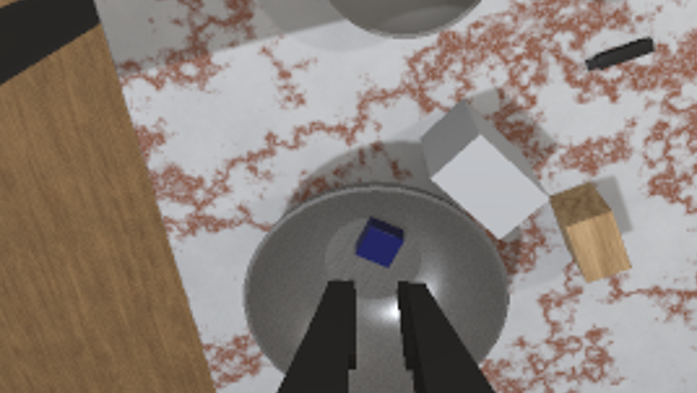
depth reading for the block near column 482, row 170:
384 mm
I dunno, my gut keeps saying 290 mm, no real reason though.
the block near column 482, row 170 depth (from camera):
384 mm
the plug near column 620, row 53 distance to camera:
403 mm
